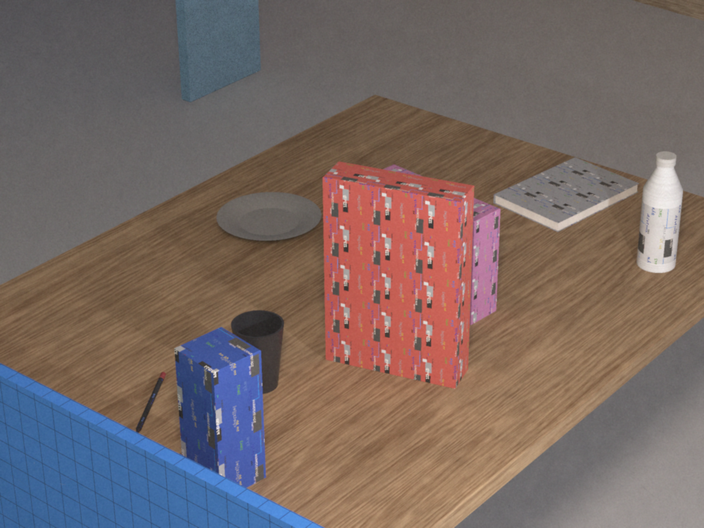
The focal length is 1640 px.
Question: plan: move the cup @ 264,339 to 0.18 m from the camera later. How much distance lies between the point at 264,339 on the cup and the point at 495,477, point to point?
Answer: 0.36 m

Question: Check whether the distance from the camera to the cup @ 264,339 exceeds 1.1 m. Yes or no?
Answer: yes

